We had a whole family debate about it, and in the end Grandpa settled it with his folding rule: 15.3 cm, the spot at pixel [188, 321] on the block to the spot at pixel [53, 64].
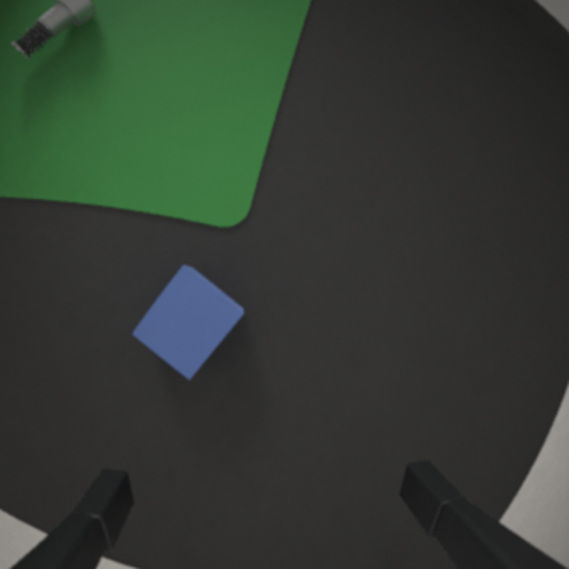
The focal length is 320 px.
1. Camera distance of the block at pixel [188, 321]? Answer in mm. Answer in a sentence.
The camera sees the block at pixel [188, 321] at a depth of 97 mm.
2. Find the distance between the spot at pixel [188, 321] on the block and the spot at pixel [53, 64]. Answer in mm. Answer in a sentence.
Between the spot at pixel [188, 321] on the block and the spot at pixel [53, 64], the distance is 153 mm.
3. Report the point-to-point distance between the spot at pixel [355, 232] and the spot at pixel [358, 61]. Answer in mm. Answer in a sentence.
The 3D distance between the spot at pixel [355, 232] and the spot at pixel [358, 61] comes to 88 mm.
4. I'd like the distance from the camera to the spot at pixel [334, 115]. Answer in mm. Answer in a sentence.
The camera depth at the spot at pixel [334, 115] is 123 mm.
